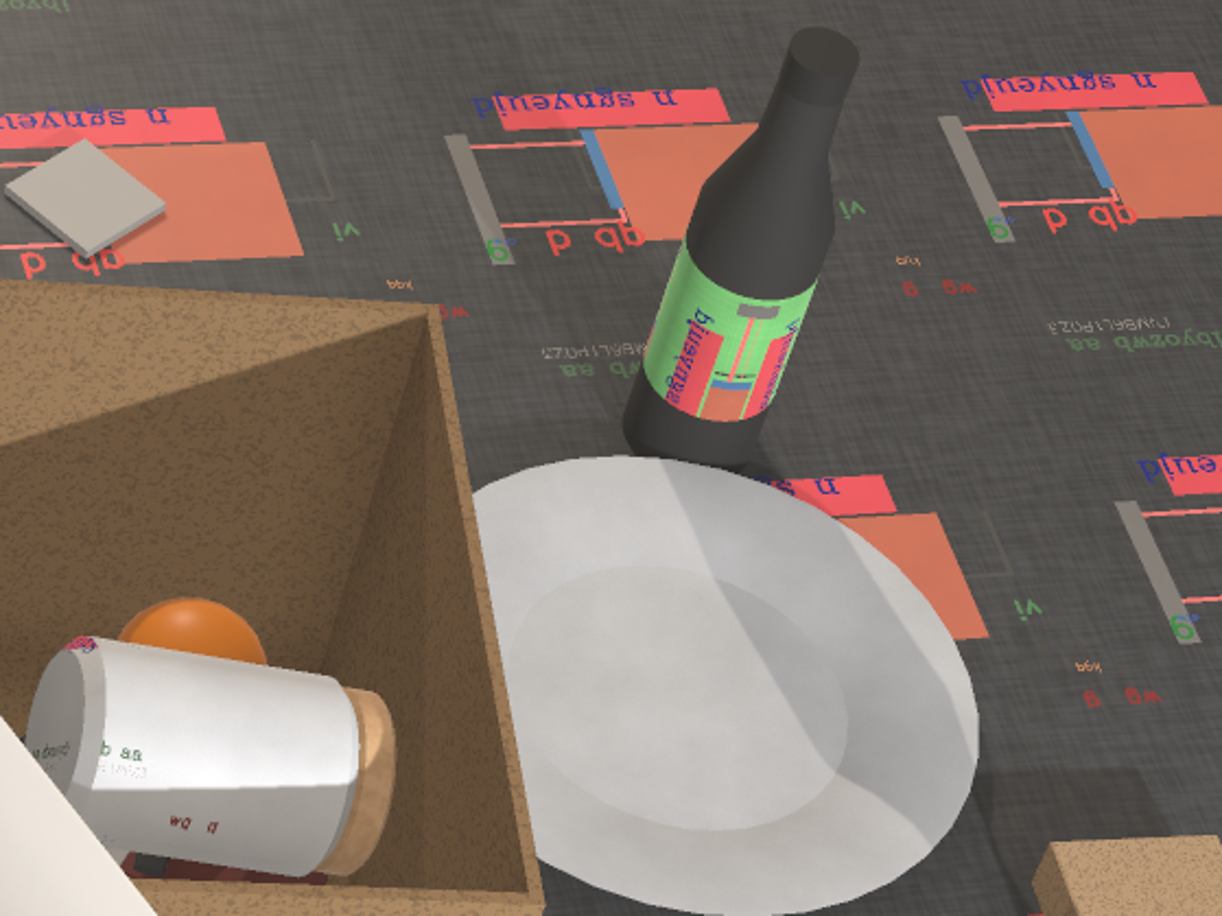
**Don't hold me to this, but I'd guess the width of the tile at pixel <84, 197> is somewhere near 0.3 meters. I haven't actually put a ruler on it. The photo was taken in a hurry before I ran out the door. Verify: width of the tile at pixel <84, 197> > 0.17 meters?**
No

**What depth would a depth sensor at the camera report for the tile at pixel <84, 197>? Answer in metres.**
2.47 meters

